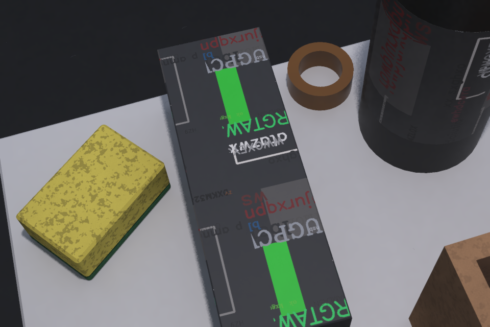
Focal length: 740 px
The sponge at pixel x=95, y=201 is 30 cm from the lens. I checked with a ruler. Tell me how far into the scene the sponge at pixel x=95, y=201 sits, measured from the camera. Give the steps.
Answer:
Distance from the camera = 30.0 cm (as stated)
There's nothing to calculate: the depth is 30.0 cm.
